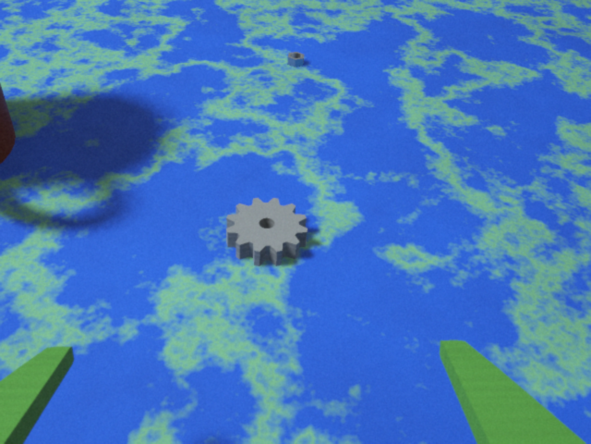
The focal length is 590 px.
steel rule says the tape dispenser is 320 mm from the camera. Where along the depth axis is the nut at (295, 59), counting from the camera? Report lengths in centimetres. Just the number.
35.7
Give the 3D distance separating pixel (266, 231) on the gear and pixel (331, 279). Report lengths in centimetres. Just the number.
3.2
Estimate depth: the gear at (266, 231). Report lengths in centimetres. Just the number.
23.6
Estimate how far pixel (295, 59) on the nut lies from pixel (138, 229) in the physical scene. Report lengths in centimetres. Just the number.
16.5
